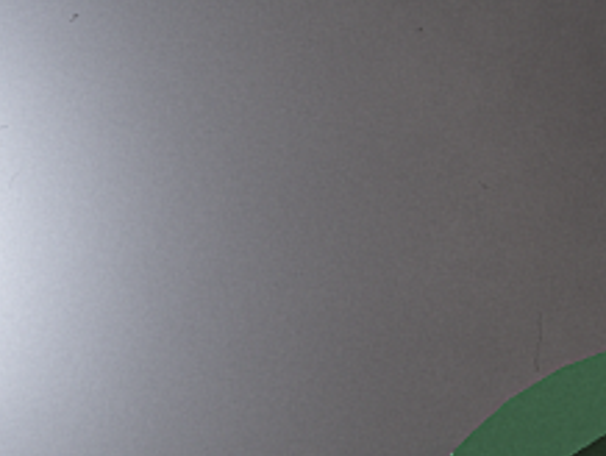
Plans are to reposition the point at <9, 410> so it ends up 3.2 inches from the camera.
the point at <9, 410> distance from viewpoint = 5.8 inches.
